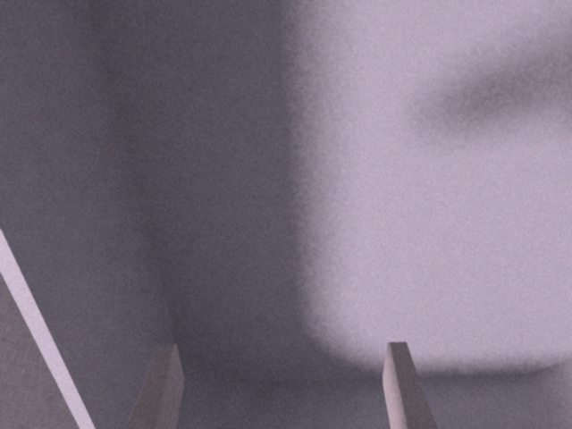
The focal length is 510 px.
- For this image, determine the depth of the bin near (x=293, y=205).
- 21.3 centimetres or so.
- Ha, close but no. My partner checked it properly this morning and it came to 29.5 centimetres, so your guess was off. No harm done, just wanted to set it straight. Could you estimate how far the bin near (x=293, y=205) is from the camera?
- Based on your figure, 29.5 centimetres.
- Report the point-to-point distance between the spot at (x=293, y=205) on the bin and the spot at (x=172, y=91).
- I get 9.2 centimetres.
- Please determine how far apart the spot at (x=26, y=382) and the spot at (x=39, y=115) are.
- 29.9 centimetres
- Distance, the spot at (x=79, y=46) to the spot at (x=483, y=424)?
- It comes to 34.3 centimetres.
